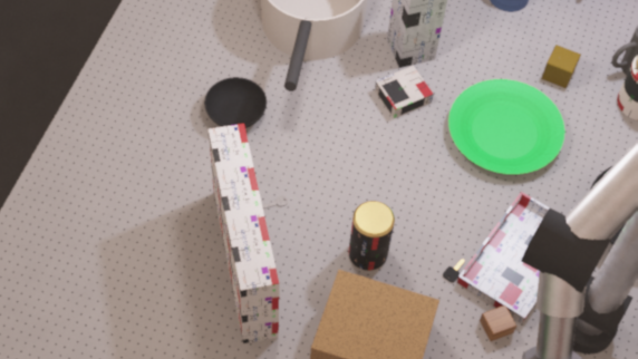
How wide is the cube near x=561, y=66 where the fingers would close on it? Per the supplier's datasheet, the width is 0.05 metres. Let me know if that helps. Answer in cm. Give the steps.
Physical size = 5.0 cm, as given
There's nothing to calculate: the width is 5.0 cm.
